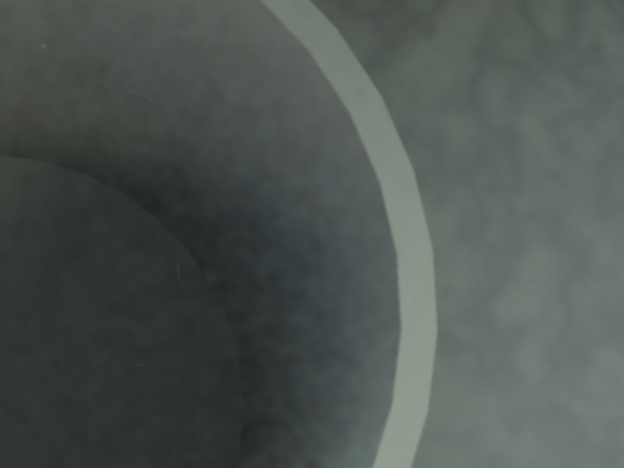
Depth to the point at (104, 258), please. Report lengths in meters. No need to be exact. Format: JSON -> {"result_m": 0.57}
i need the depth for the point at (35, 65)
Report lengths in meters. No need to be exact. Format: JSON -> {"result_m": 0.55}
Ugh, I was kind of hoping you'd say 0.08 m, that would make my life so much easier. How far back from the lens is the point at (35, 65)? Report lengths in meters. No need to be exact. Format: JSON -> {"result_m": 0.55}
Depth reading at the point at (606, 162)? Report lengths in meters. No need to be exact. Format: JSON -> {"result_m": 0.58}
